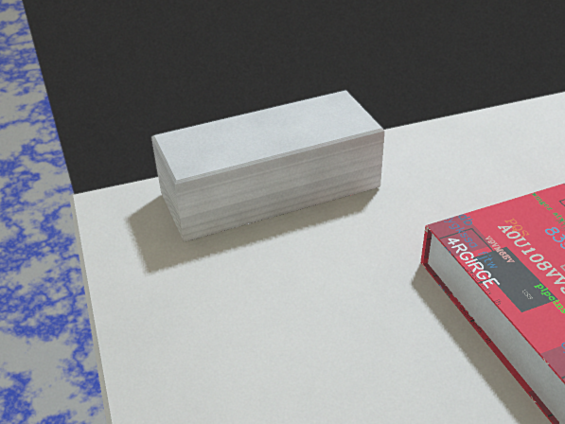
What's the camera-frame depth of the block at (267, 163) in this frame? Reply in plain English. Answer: 11.9 in or so.
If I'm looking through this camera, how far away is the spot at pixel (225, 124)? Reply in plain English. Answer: I'd estimate 12.7 in.
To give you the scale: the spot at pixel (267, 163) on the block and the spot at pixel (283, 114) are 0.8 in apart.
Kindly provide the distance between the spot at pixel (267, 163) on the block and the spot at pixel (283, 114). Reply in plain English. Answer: Using the given value, 0.8 in.
